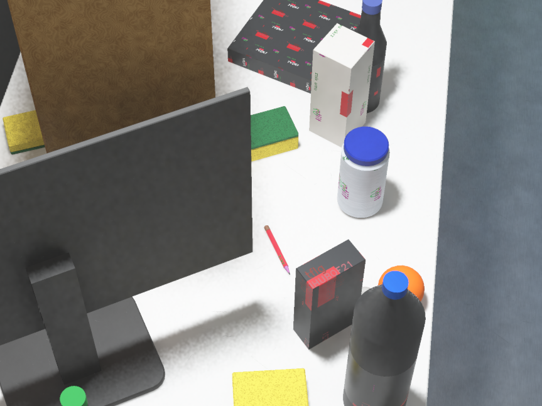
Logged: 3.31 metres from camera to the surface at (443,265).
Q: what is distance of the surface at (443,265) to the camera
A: 3.31 metres
